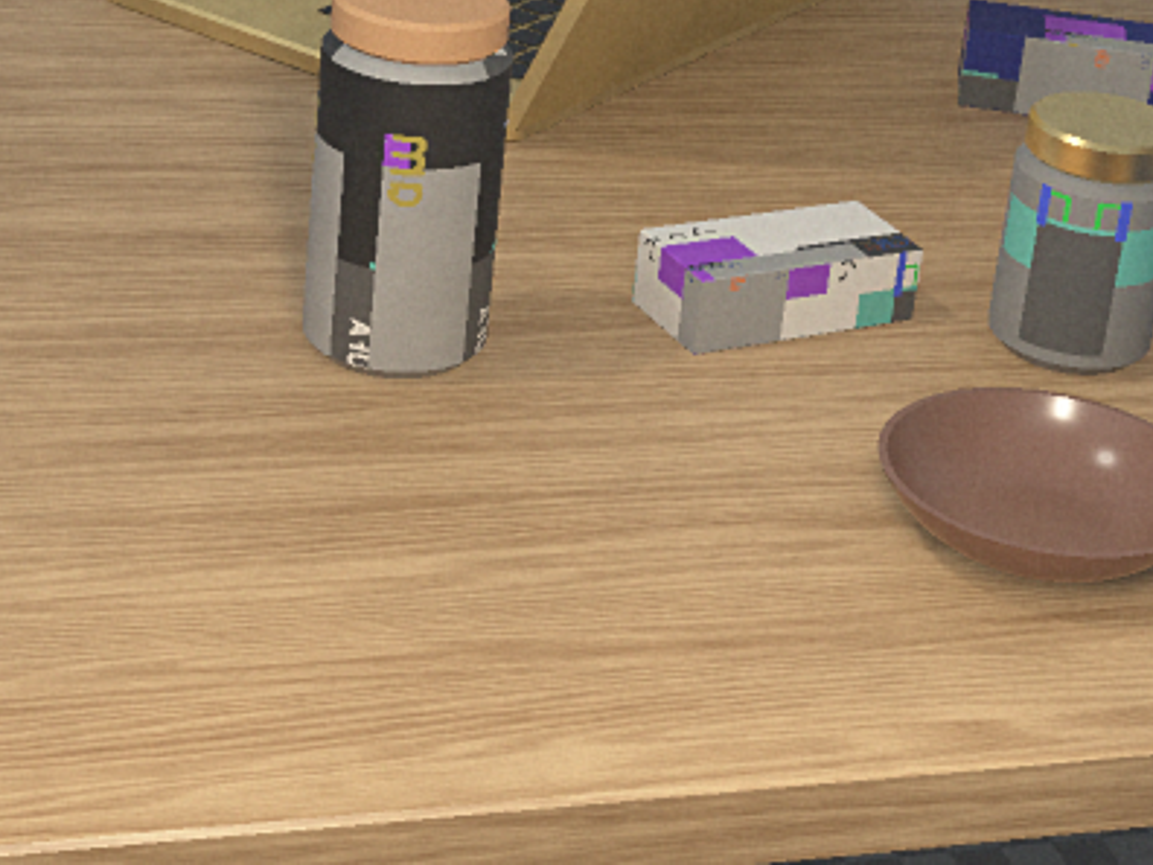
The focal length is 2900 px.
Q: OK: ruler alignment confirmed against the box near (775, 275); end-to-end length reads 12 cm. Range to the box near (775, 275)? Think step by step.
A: Actual span: about 12.0 cm (as stated)
Edges: (632, 297), (921, 257)
Apparent span = sqrt((921 - 632)^2 + (297 - 257)^2) = 292 px
Distance from the camera = focal length * actual span / apparent span = 2900 * 12.0 / 292 = 119.2 cm
